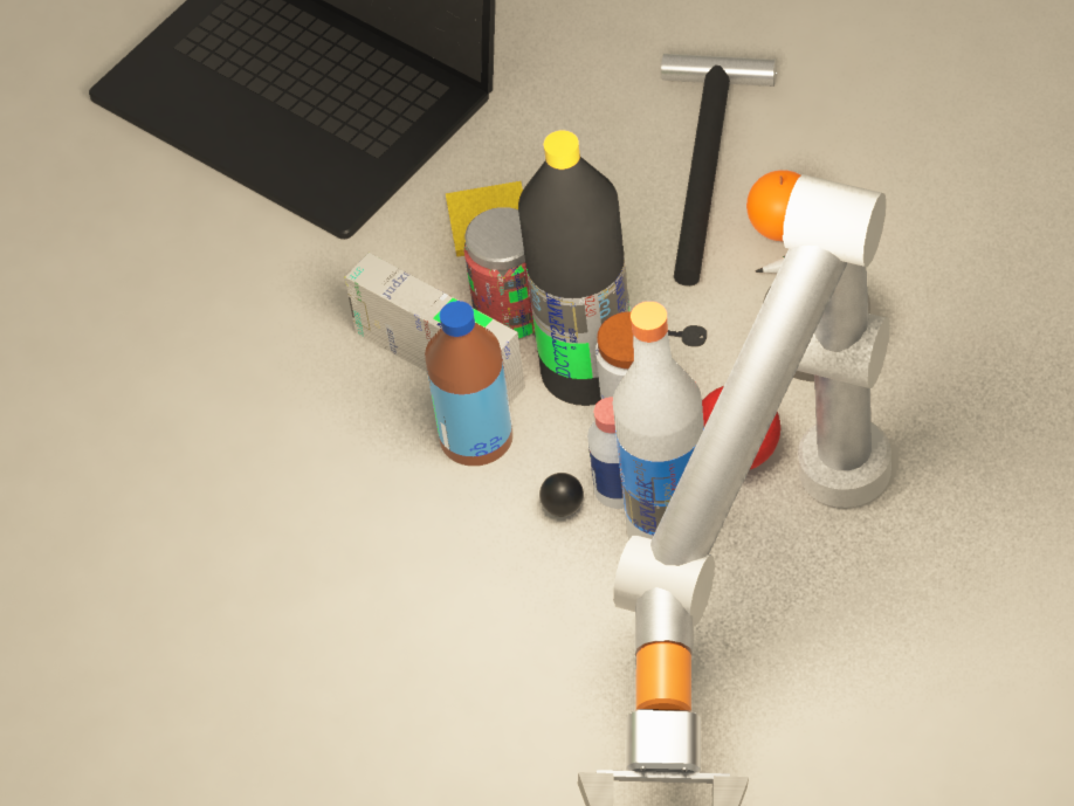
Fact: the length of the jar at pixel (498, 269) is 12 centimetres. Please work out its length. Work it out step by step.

Real span = 12.0 cm (as stated)
There's nothing to calculate: the length is 12.0 cm.
